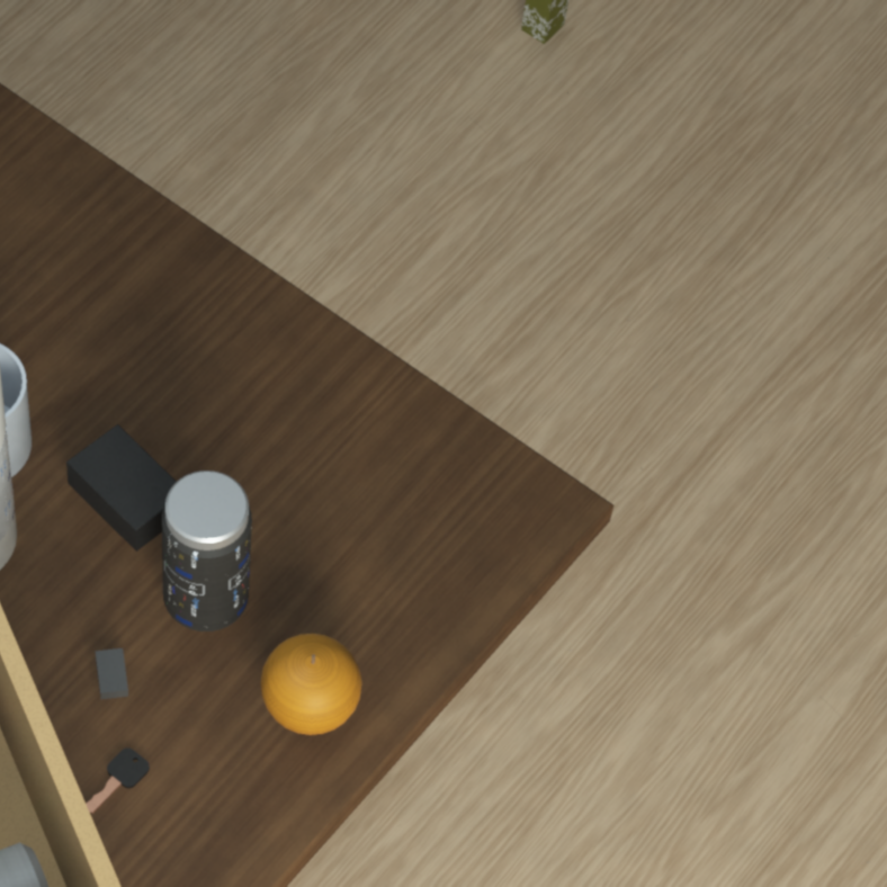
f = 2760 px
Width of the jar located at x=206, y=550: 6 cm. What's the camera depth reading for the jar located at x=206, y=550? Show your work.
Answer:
Real span = 6.0 cm (given)
Endpoints: (162, 550), (250, 550)
Span in pixels = 250 - 162 = 88 px
Depth = focal length * real span / span in pixels = 2760 * 6.0 / 88 = 188.2 cm
